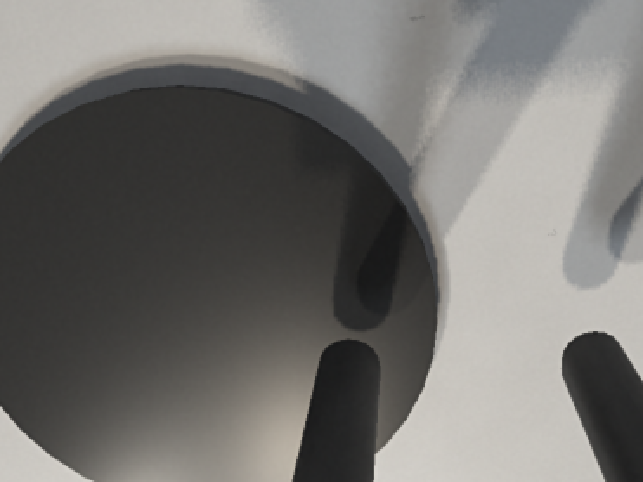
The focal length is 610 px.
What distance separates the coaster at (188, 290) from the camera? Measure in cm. Roughly 12.1 cm from the viewpoint.
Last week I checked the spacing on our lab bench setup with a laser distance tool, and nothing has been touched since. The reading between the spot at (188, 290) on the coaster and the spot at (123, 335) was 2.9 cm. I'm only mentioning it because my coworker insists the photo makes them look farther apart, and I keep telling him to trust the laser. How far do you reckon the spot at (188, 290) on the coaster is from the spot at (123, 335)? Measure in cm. That's given as 2.9 cm.
